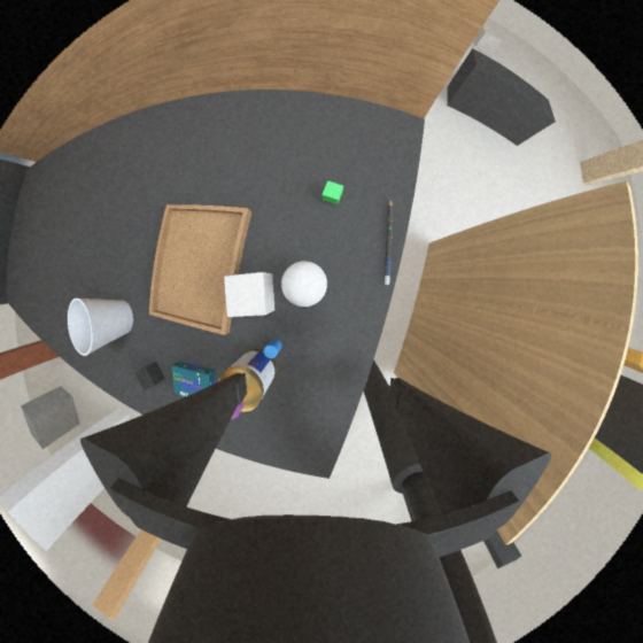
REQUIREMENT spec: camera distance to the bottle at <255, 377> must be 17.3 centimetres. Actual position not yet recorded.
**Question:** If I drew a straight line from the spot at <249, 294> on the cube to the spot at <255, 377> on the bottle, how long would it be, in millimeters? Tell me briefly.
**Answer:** Around 96 millimeters.

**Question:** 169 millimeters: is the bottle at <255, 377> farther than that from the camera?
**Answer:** yep

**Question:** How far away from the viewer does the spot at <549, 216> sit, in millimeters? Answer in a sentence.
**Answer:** The camera is 300 millimeters from the spot at <549, 216>.

